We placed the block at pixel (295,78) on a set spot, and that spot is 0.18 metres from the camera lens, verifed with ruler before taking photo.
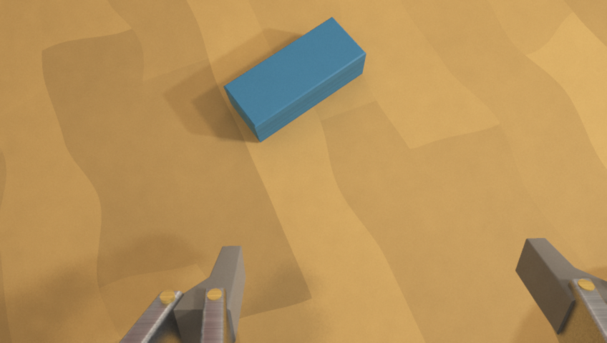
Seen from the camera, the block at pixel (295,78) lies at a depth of 0.18 metres.
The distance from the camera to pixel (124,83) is 0.204 metres.
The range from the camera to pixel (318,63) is 0.182 metres.
